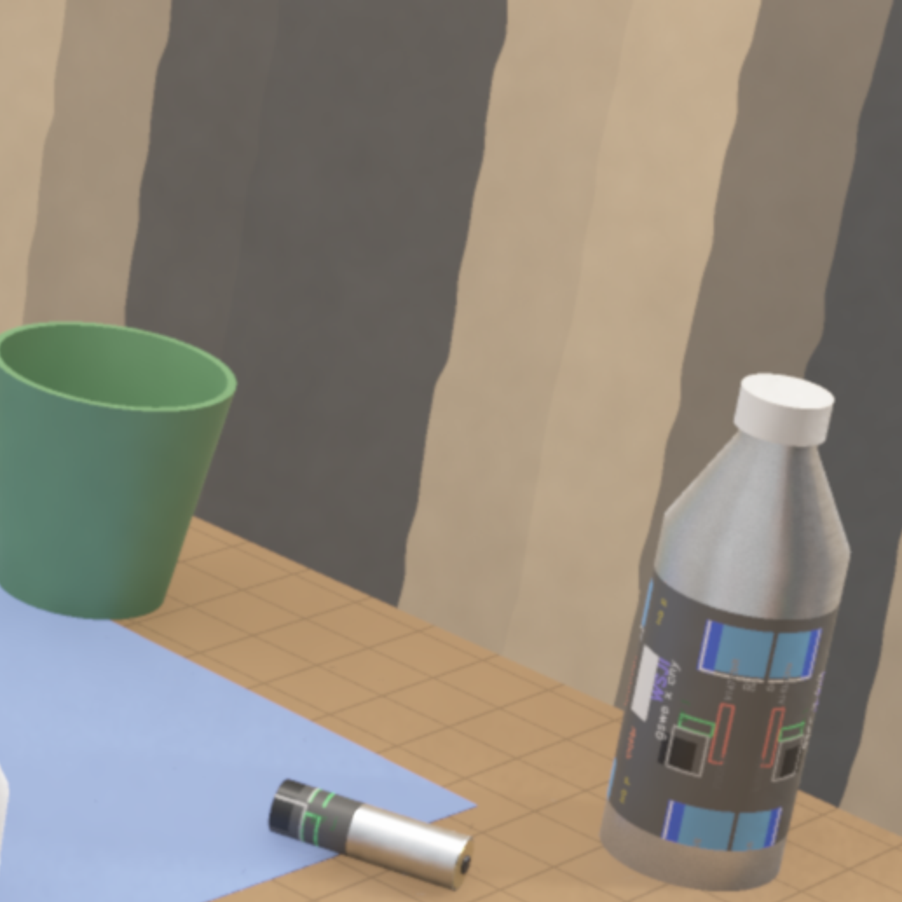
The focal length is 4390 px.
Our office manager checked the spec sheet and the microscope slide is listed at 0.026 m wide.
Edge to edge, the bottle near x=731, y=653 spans 0.06 m.
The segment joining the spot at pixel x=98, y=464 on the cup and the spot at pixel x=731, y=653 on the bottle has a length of 0.25 m.
